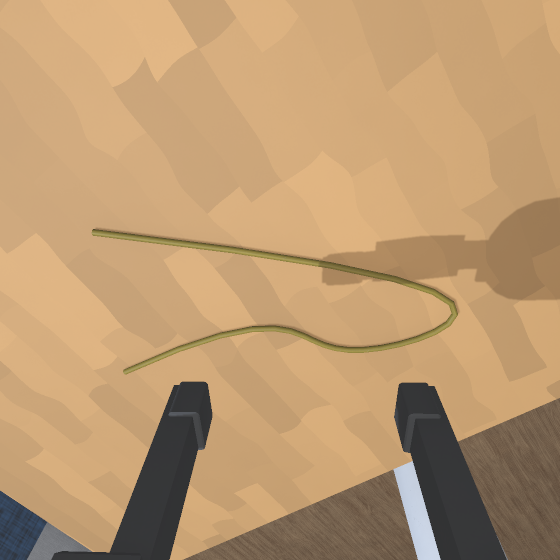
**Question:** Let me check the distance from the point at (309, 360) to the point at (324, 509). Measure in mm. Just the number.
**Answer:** 1325

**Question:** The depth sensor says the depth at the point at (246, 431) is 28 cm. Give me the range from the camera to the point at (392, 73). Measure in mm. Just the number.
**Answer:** 180

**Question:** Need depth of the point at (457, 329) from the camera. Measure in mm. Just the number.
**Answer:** 240

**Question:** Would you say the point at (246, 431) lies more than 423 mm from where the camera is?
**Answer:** No

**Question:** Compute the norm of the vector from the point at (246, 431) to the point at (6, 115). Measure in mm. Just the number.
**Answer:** 229

